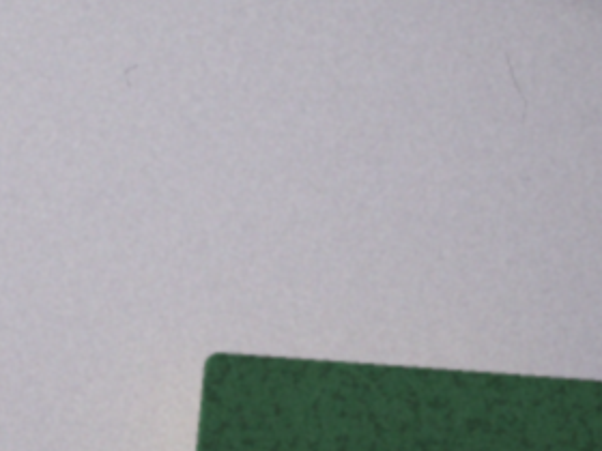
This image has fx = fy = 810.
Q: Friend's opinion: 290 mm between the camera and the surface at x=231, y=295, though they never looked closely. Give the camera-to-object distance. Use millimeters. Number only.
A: 210
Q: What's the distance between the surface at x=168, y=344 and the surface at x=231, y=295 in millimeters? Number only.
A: 19
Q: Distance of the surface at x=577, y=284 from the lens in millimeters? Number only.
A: 219
